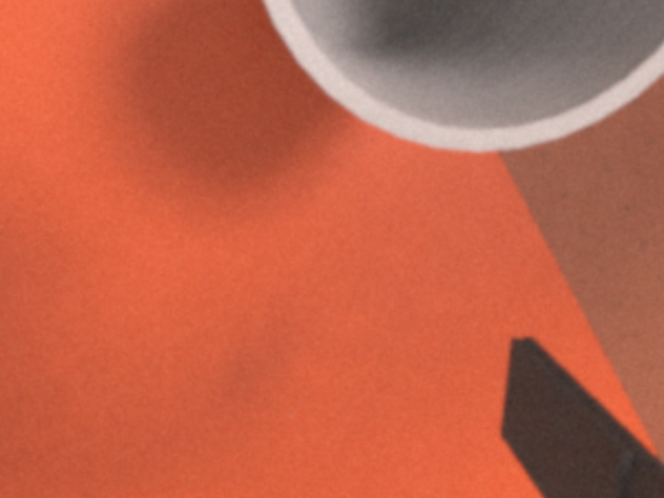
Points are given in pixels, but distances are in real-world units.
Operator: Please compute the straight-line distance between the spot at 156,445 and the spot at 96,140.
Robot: 105 mm.
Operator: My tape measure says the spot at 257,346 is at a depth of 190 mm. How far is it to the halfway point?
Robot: 95 mm.
